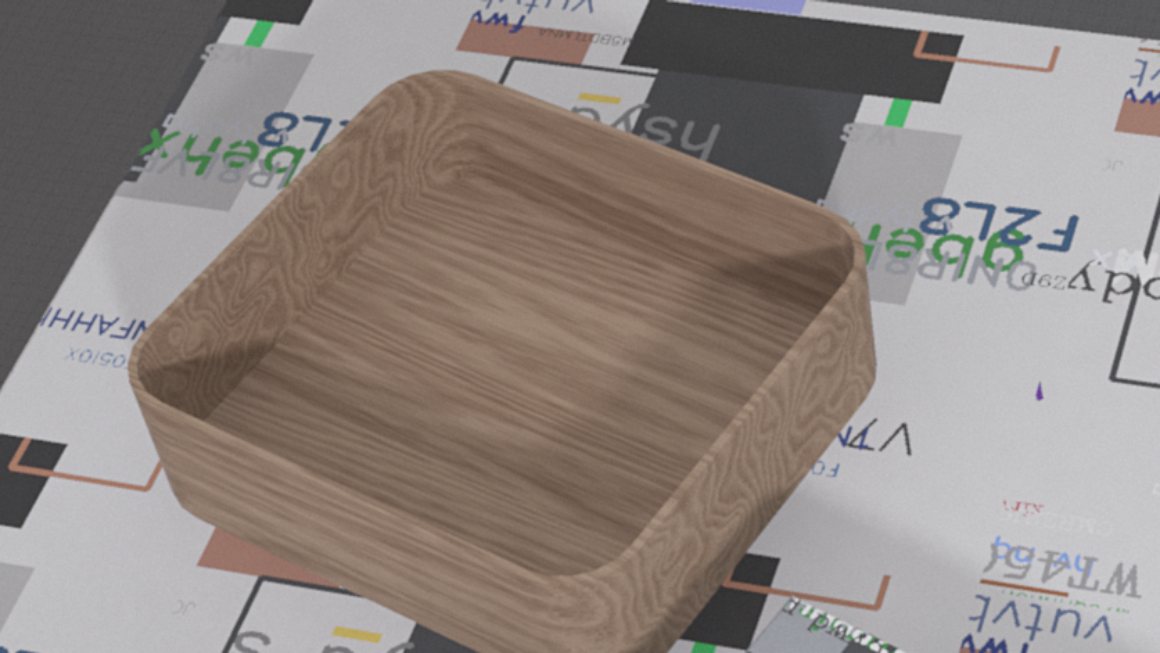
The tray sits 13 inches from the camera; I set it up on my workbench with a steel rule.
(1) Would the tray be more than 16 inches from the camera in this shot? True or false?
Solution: false
